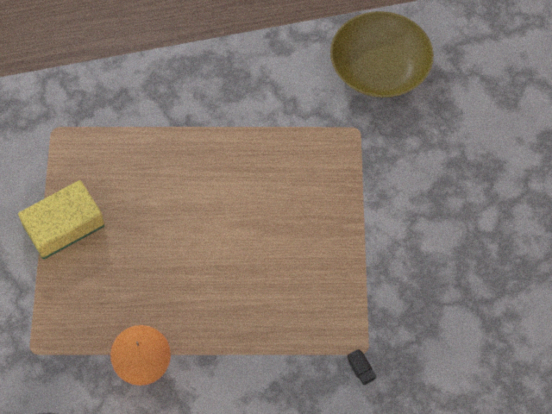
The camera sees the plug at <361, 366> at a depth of 1.52 m.
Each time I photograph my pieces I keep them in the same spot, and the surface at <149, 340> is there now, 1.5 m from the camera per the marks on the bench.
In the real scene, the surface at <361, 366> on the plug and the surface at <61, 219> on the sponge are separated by 0.44 m, point to point.
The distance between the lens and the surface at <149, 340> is 1.5 m.
